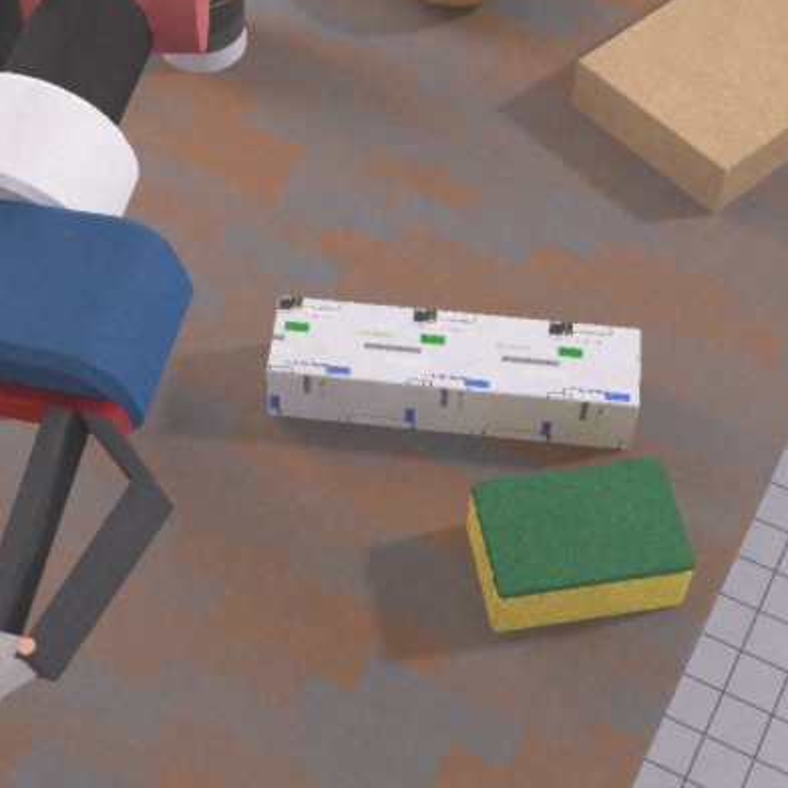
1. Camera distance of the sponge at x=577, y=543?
The camera sees the sponge at x=577, y=543 at a depth of 74.2 cm.
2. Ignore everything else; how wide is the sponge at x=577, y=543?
The width of the sponge at x=577, y=543 is 6.5 cm.
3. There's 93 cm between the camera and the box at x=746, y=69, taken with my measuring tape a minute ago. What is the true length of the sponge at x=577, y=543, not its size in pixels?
Along its longest axis, the sponge at x=577, y=543 measures 9.3 cm.
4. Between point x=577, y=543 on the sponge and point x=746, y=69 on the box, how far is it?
Taking depth into account, point x=746, y=69 on the box and point x=577, y=543 on the sponge are 32.4 cm apart.
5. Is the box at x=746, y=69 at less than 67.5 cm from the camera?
no
